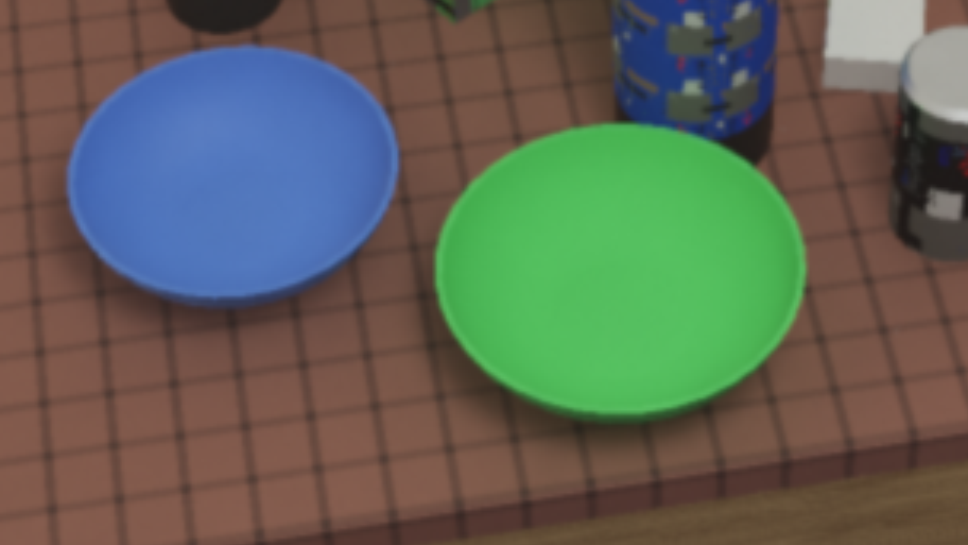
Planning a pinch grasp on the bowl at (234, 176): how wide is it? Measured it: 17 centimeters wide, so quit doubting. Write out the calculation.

Physical size = 17.0 cm (as stated)
Answer: 17.0 cm
